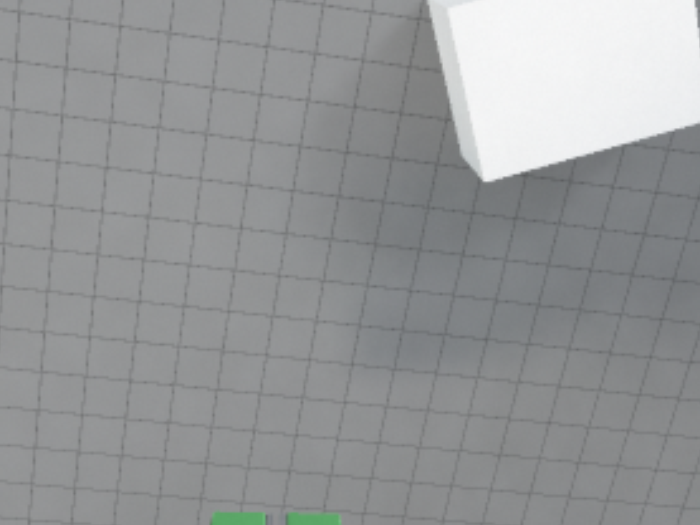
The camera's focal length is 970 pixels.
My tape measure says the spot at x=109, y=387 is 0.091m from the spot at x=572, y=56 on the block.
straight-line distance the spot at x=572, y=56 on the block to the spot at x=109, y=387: 0.091m
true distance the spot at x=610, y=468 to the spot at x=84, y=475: 0.094m
